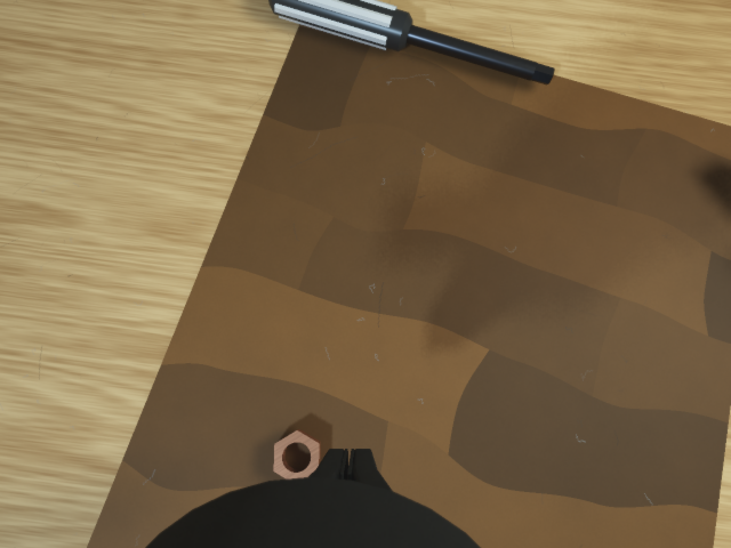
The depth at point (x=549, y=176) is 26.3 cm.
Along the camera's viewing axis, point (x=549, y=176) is 26.3 cm out.
